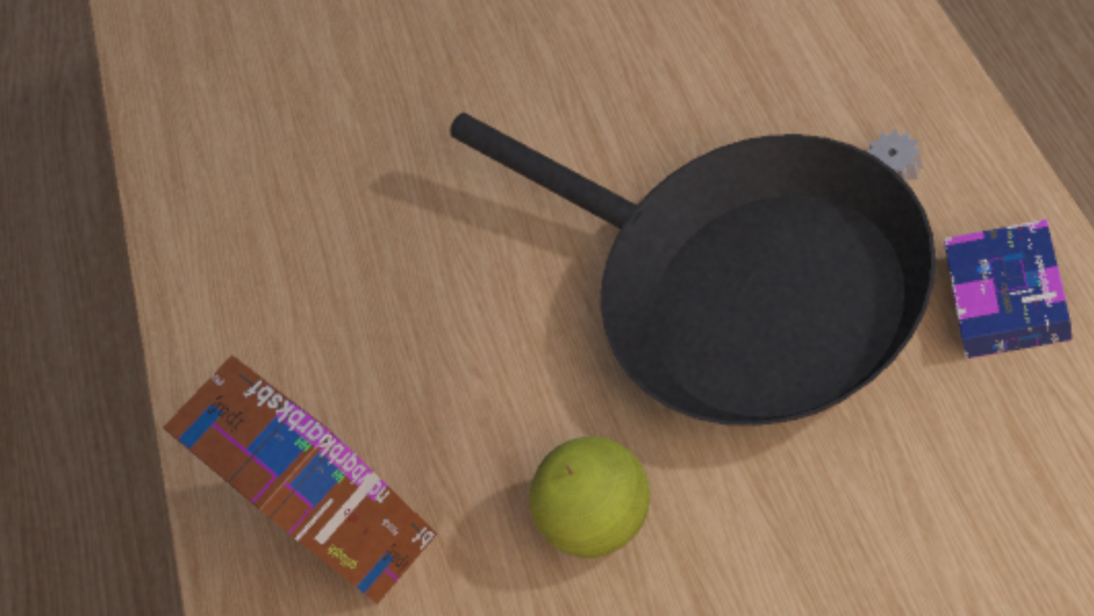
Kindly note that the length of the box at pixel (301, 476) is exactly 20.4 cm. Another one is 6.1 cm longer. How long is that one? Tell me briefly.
It works out to 26.5 cm.
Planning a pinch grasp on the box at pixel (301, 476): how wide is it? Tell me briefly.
6.5 cm wide.
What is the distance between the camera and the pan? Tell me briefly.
It's 117.8 cm away.
